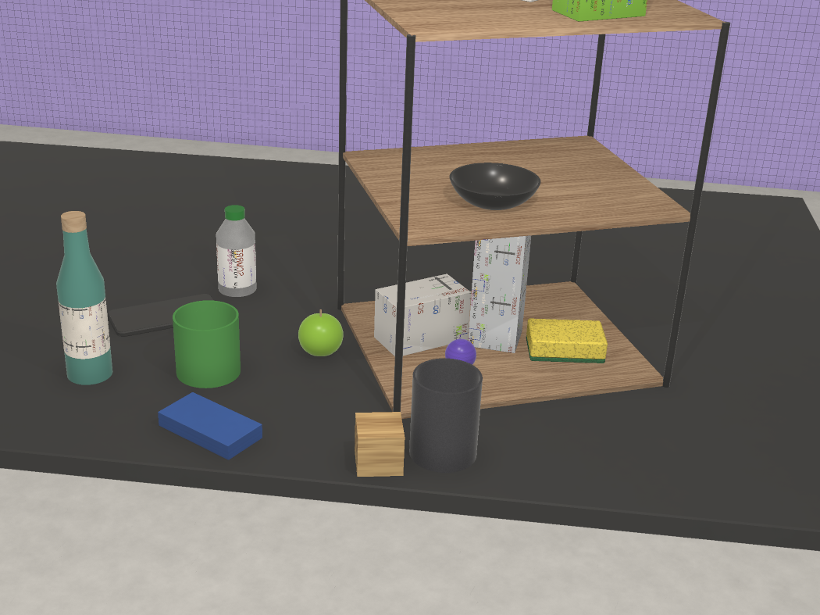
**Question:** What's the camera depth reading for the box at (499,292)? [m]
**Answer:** 1.56

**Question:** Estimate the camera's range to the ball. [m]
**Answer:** 1.53

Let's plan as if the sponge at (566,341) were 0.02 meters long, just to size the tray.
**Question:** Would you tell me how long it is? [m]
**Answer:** 0.11

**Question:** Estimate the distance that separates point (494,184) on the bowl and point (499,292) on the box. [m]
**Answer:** 0.16

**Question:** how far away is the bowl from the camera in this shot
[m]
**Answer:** 1.48

